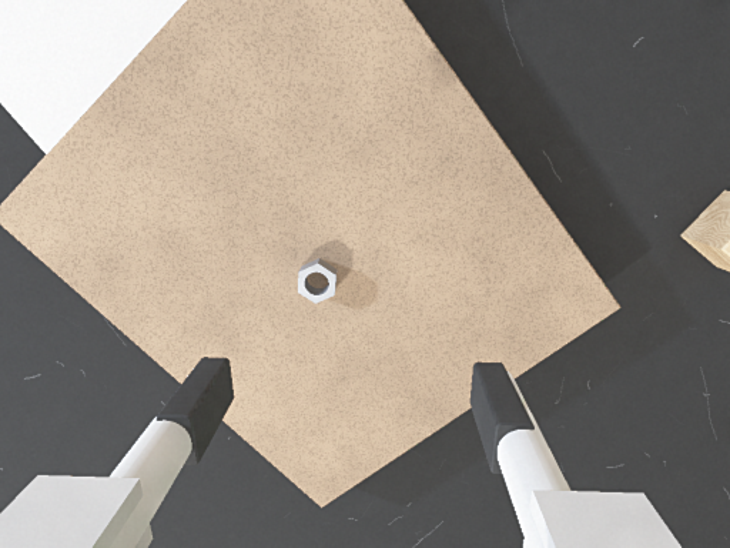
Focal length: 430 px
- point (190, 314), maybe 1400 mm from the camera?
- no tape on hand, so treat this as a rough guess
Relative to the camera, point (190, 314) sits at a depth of 240 mm.
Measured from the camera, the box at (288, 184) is 217 mm away.
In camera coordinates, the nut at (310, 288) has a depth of 230 mm.
